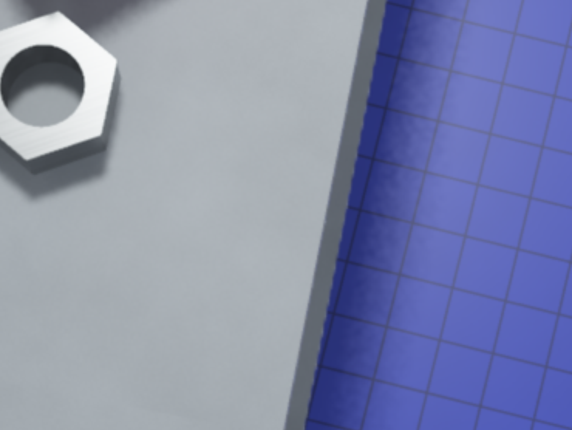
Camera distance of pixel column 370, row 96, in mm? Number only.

977

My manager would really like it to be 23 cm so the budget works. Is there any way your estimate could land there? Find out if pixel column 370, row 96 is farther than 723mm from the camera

Yes.

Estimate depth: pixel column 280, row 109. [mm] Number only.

759

